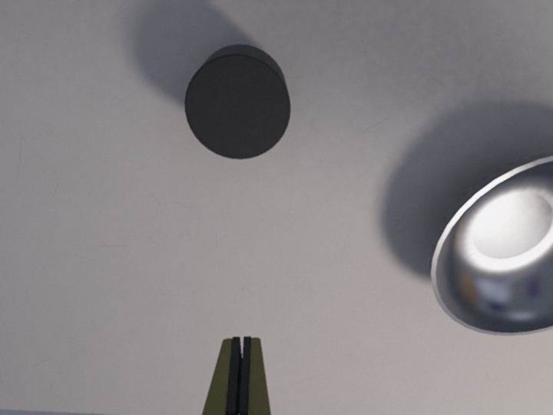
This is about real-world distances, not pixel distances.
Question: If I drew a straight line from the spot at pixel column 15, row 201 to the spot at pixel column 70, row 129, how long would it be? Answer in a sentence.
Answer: It's about 70 millimetres.

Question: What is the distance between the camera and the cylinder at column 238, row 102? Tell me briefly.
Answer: Depth: 198 millimetres.

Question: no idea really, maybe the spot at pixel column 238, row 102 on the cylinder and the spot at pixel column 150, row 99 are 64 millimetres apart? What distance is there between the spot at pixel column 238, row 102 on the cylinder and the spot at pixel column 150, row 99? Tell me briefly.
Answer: Straight line: 68 millimetres.

